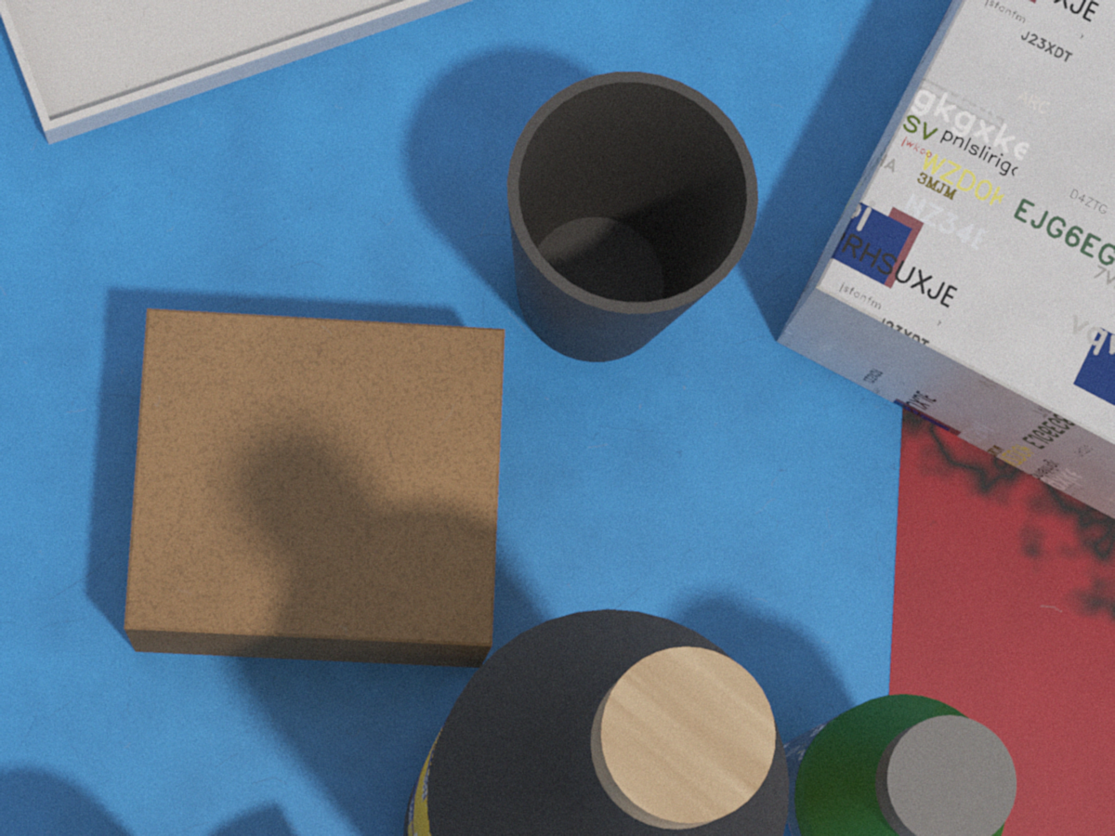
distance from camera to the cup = 0.773 m
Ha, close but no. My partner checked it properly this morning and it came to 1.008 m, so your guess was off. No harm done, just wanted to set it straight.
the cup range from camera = 1.008 m
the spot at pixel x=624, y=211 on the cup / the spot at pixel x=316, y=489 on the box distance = 0.172 m
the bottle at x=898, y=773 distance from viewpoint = 0.786 m
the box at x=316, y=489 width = 0.126 m
